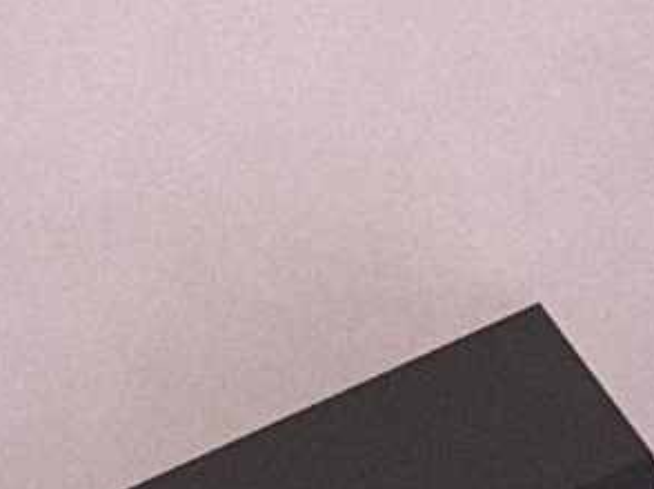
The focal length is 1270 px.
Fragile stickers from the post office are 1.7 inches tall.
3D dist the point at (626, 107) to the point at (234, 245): 1.8 inches
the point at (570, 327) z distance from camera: 6 inches
